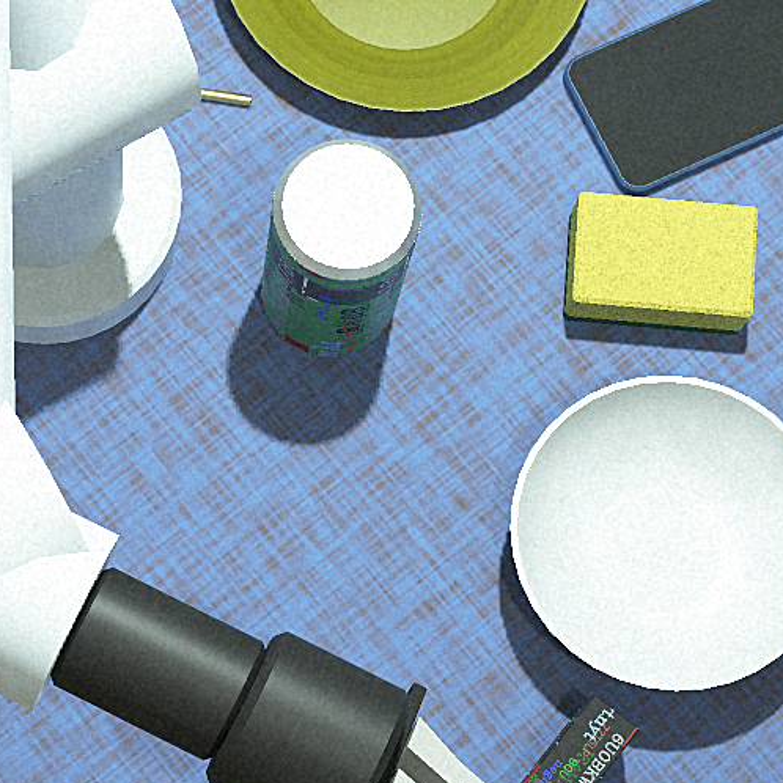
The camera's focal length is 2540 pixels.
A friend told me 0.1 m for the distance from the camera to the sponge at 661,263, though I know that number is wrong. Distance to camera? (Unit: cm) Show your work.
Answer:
Physical size ≈ 6.1 cm
Edges: (655, 328), (666, 199)
Size in pixels = √((666 − 655)² + (328 − 199)²) = 129 px
Depth = focal length × physical size / size in pixels = 2540 × 6.1 / 129 = 120.1 cm
